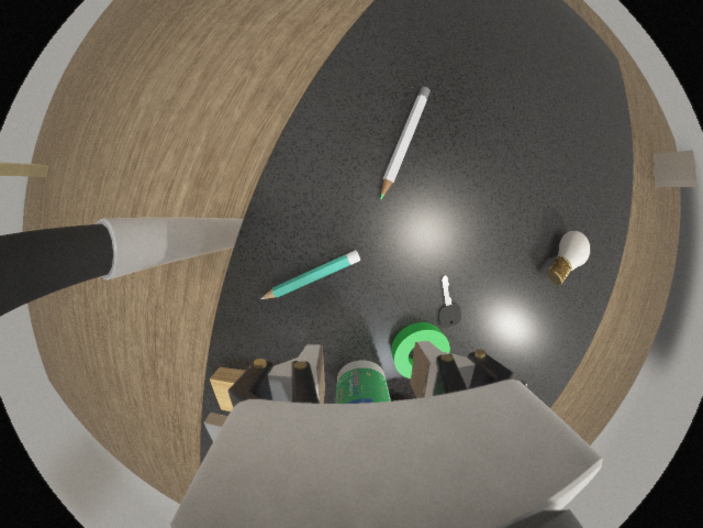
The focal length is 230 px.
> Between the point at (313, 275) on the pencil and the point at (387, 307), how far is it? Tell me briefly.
Approximately 81 mm.
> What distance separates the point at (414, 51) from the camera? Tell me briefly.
Roughly 185 mm.
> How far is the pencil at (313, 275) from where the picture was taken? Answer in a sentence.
It's roughly 216 mm from the lens.
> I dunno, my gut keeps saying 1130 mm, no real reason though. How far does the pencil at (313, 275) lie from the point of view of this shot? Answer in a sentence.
I'd say 216 mm.
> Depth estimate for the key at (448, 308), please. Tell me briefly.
Around 231 mm.
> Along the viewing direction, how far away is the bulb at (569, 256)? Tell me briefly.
Somewhere near 193 mm.
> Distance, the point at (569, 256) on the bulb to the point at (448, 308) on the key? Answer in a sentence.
I'd say 171 mm.
